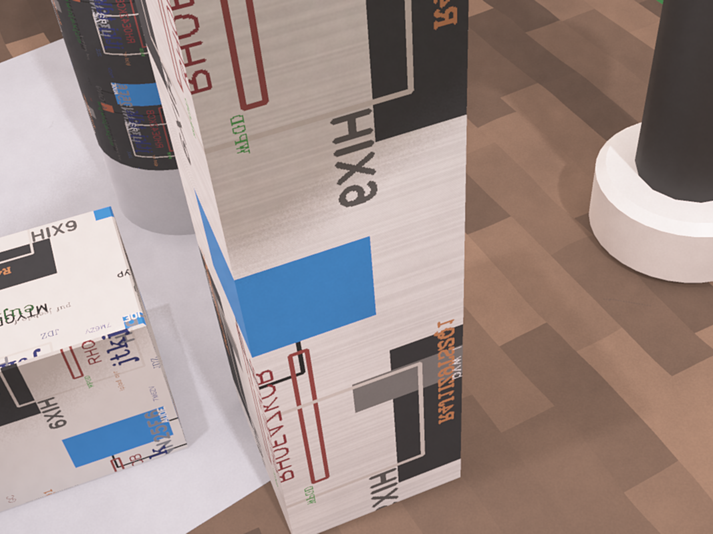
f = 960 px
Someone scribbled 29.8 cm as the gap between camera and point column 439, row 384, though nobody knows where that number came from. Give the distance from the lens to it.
Approximately 31 cm.
